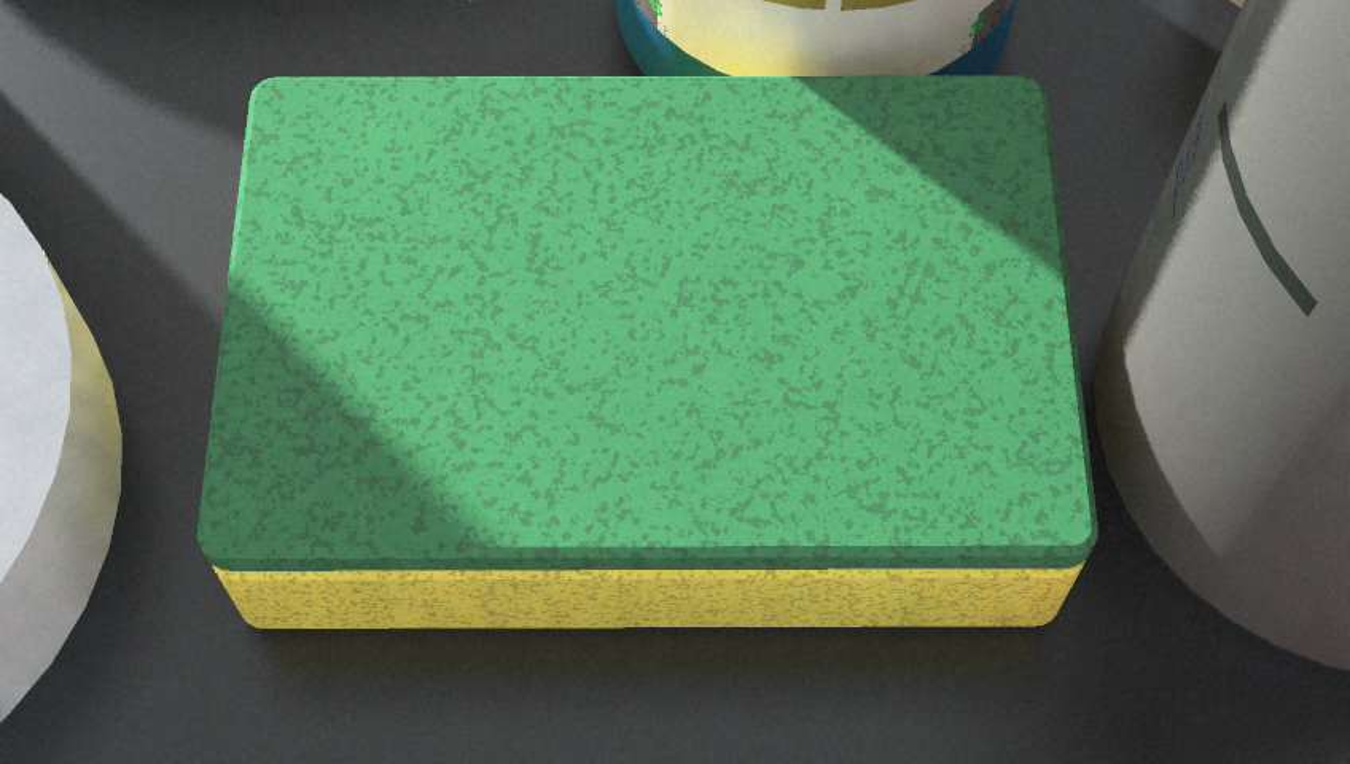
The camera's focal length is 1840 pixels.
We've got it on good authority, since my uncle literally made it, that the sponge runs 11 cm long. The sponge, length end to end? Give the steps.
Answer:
Real size ≈ 11.0 cm, as given
There's nothing to calculate: the length is 11.0 cm.
